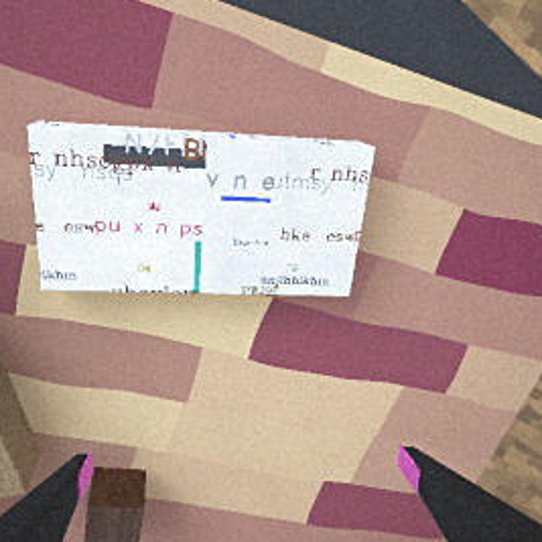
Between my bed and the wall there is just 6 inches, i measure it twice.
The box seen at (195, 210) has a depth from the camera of 11 inches.
